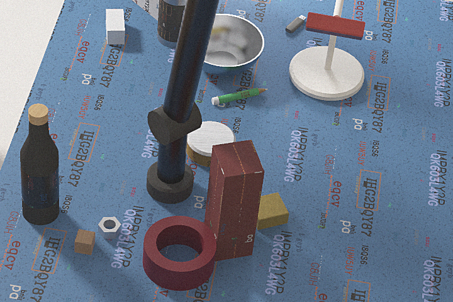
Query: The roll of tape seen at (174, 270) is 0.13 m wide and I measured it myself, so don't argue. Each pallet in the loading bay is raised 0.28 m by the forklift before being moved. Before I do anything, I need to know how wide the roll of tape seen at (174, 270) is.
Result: 0.13 m
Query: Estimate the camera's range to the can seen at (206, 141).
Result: 2.65 m
